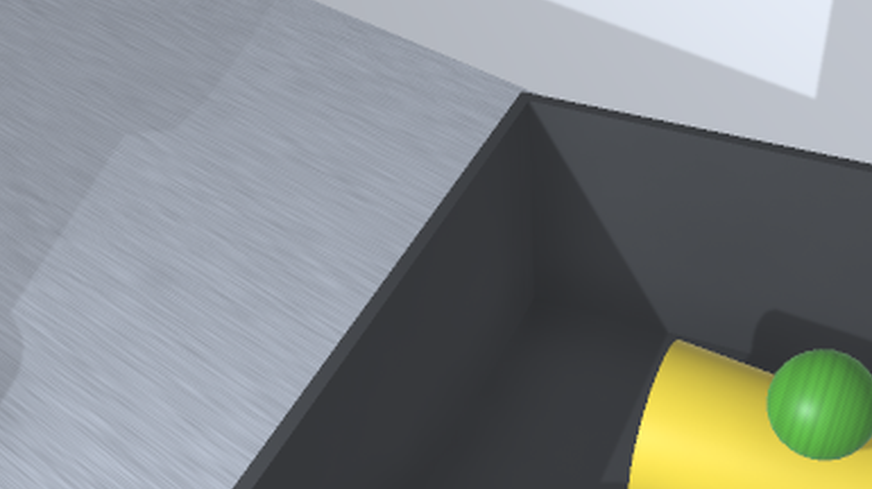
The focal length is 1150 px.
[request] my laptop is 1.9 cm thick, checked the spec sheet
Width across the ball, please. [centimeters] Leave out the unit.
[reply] 3.8
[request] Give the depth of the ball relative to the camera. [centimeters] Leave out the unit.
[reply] 39.2
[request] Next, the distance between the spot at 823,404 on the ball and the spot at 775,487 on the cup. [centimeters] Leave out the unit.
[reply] 4.9
